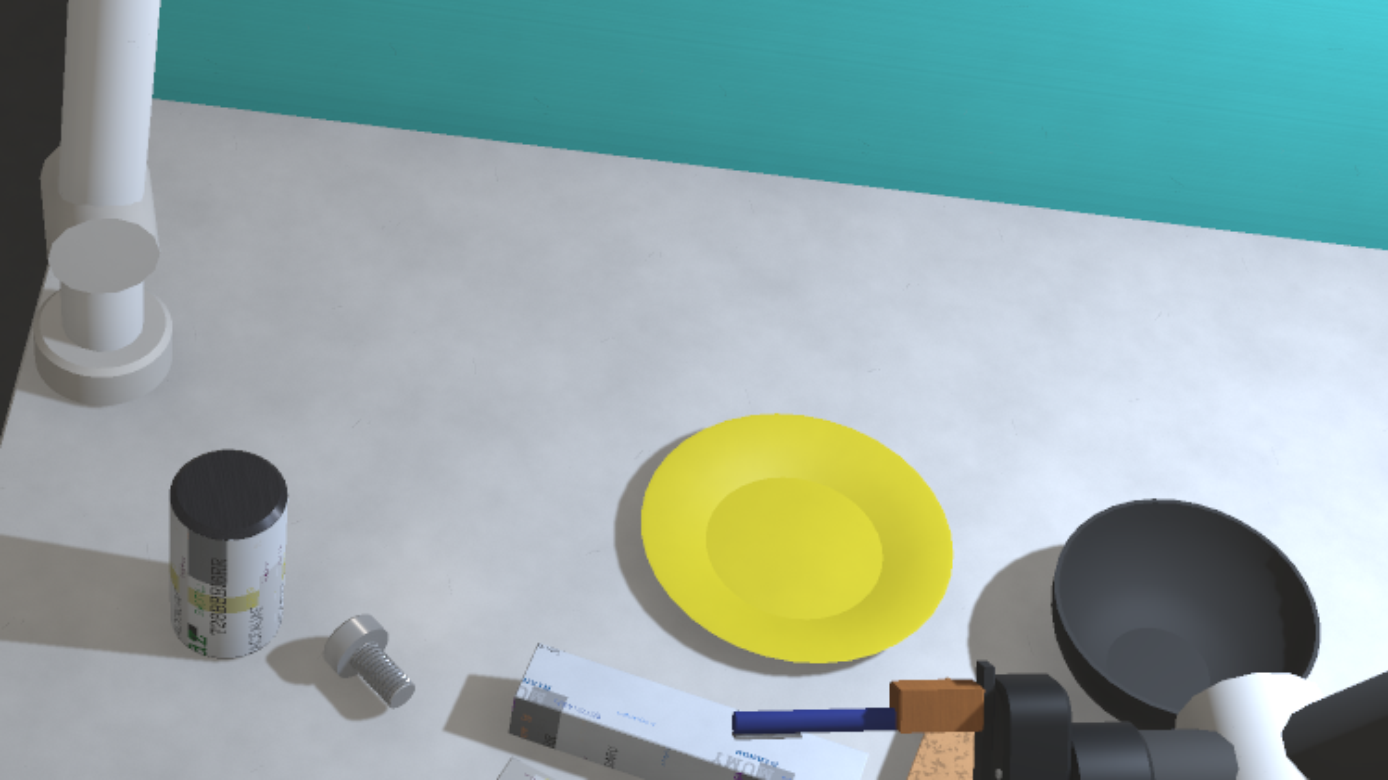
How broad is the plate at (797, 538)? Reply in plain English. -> The plate at (797, 538) has a width of 0.2 m.
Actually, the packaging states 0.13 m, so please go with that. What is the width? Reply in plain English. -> The plate at (797, 538) has a width of 0.13 m.
